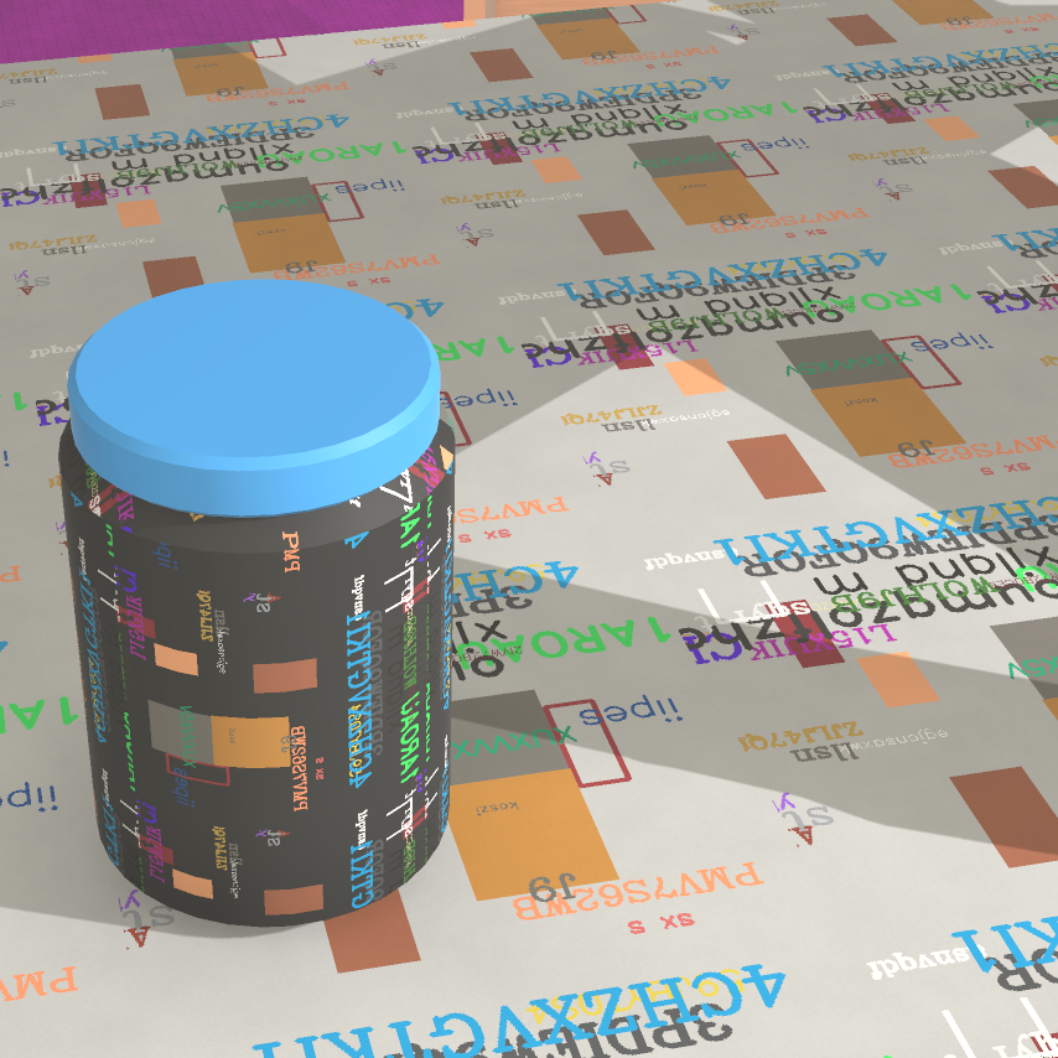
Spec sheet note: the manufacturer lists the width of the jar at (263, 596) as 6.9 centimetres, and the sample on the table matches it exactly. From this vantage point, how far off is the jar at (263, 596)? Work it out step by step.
True span ≈ 6.9 cm (your figure)
Edge pixels: (73, 603), (452, 603)
Span in the image = 452 − 73 = 379 px
Focal length ≈ 2180 px
Depth = focal length × true span ÷ span in the image = 2180 × 6.9 ÷ 379 = 39.7 cm
